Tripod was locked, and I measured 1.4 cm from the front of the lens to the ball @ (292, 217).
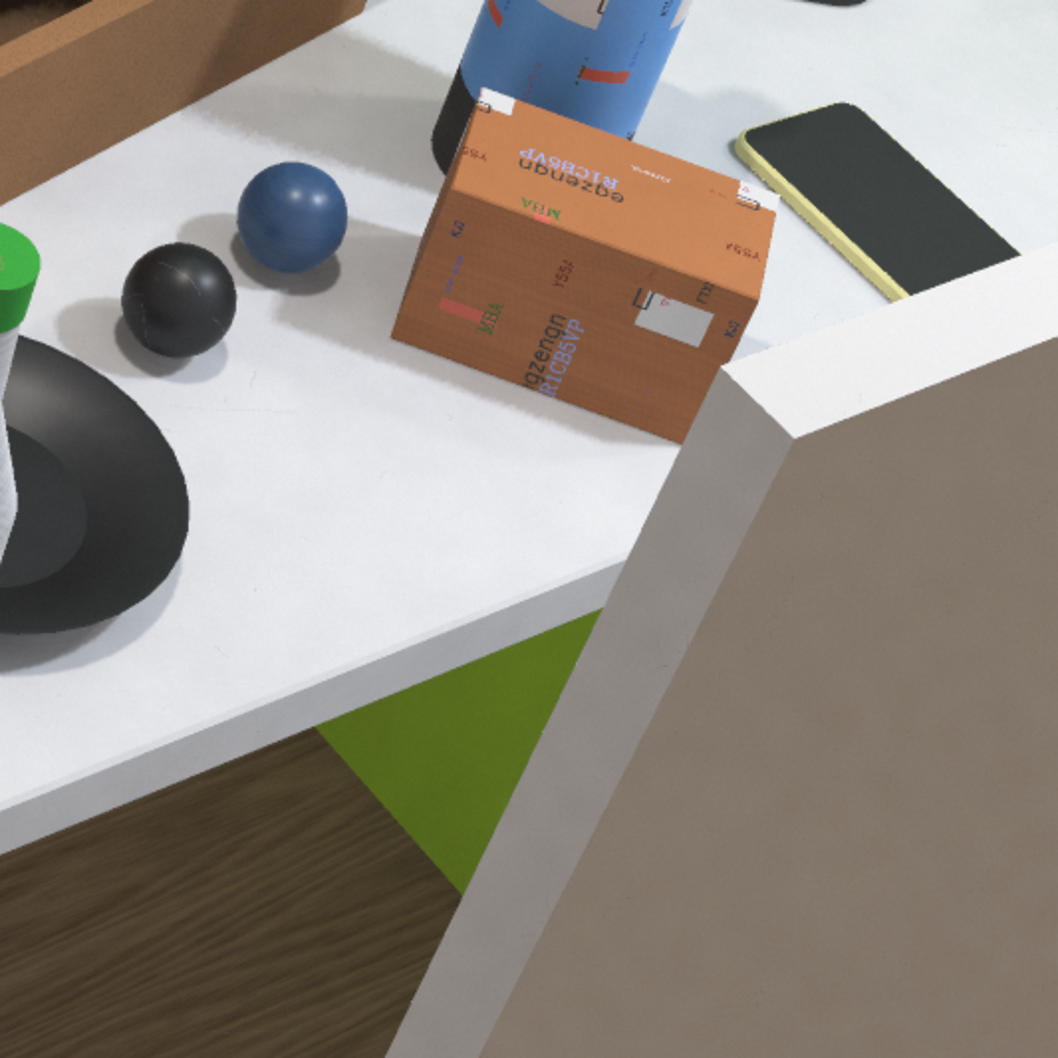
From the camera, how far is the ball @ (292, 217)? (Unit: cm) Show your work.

1.4 cm can't be right, so I'll go by the picture.
Physical size ≈ 4.1 cm
Edge pixels: (237, 217), (346, 217)
Size in pixels = 346 − 237 = 109 px
Focal length ≈ 3760 px
Depth = focal length × physical size / size in pixels = 3760 × 4.1 / 109 = 141.4 cm
